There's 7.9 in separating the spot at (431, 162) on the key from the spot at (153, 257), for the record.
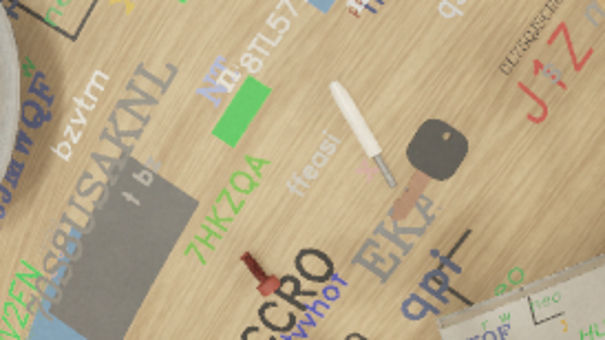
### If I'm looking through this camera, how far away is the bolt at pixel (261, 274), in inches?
12.8 in.

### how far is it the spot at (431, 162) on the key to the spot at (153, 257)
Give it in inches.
7.9 in.

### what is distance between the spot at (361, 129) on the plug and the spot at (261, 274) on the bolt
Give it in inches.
4.5 in.

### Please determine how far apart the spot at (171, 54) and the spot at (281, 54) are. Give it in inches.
2.8 in.

